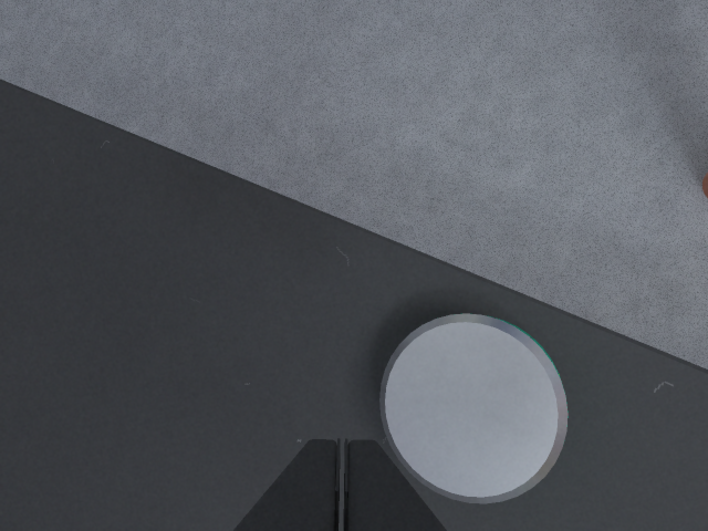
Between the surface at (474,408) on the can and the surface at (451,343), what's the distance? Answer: approximately 3 centimeters
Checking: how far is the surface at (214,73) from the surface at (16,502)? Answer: approximately 134.3 centimeters
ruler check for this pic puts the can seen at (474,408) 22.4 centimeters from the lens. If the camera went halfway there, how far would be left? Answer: 11.2 centimeters
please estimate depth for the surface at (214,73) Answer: approximately 147 centimeters
